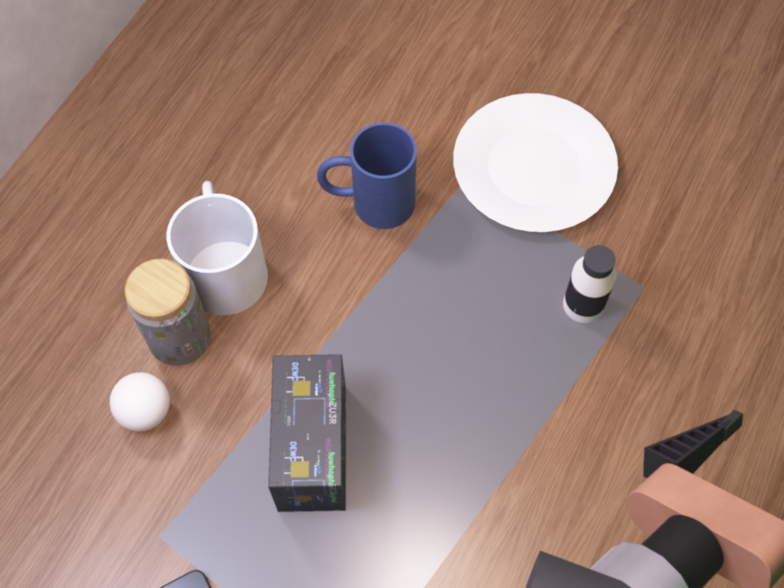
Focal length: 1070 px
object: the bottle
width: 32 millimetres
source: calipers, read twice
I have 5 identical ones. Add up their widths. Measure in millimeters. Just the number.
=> 160
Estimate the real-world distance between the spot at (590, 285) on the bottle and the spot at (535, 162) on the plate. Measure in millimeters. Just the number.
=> 159
